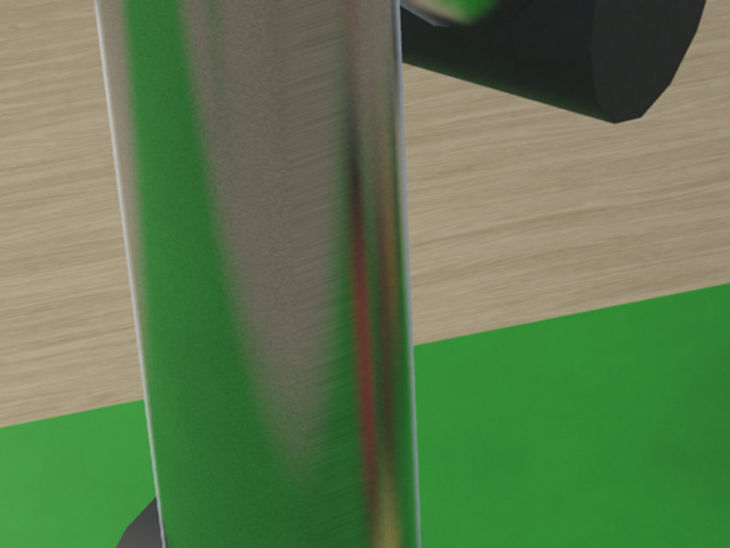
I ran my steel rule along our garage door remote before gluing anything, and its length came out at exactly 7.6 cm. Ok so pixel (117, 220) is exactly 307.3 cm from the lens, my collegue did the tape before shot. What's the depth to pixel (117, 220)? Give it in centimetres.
307.3 cm

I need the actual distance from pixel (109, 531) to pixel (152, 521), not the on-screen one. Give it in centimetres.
29.5 cm

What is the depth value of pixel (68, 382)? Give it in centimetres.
283.3 cm

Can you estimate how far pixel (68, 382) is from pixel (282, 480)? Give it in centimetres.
187.6 cm

